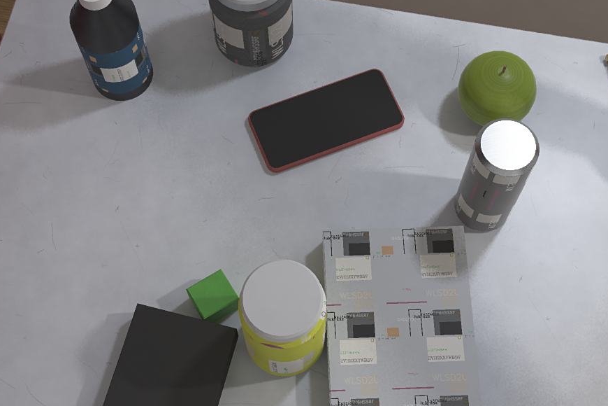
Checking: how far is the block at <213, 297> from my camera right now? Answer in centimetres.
87
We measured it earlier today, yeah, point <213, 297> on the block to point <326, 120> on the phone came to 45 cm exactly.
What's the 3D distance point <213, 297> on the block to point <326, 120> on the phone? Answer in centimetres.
45
